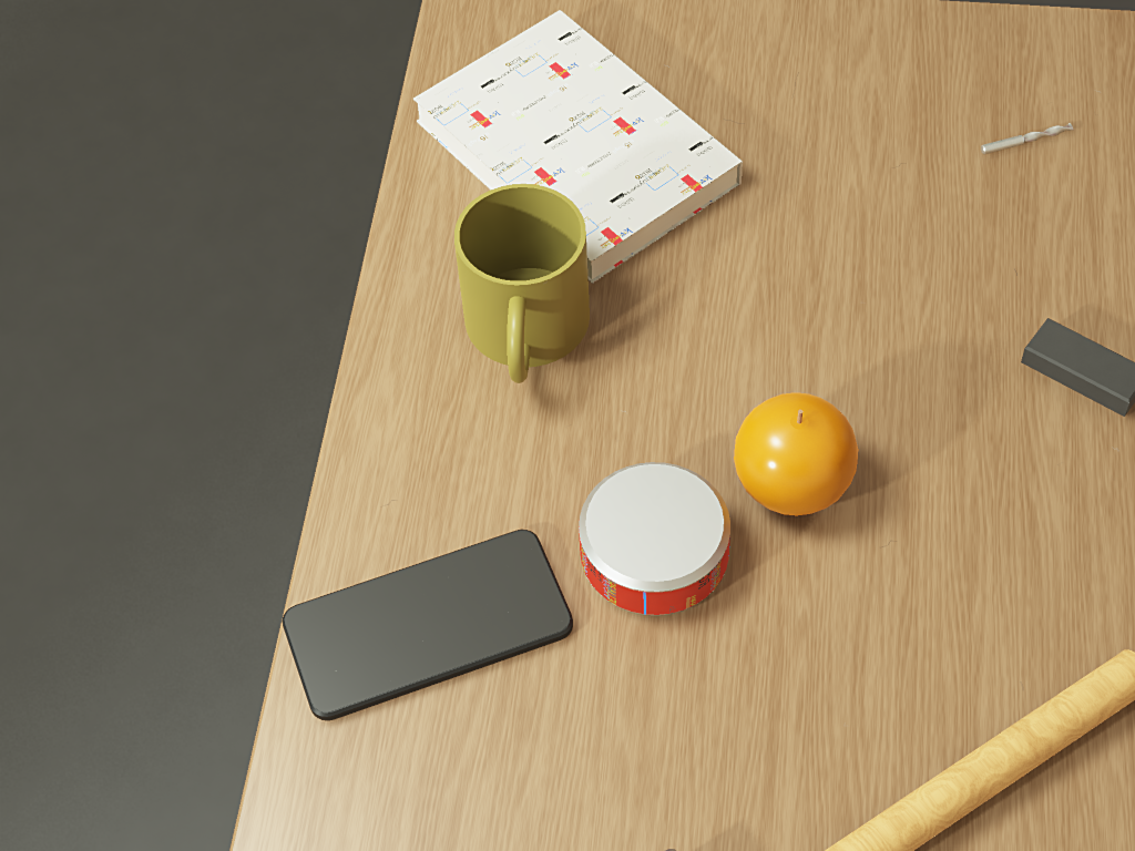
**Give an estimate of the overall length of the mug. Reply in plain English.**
The overall length of the mug works out to 4.6in.

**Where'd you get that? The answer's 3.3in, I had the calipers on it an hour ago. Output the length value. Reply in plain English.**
The true length of the mug, not its pixel size, is 3.3in.

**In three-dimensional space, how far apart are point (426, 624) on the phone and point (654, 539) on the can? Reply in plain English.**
The vector from point (426, 624) on the phone to point (654, 539) on the can has a length of 3.8in.

